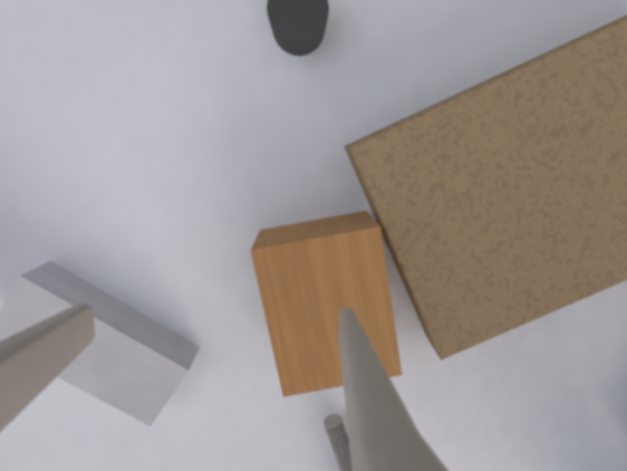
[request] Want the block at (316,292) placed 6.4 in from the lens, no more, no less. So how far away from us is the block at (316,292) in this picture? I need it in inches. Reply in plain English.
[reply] 6.8 in or so.
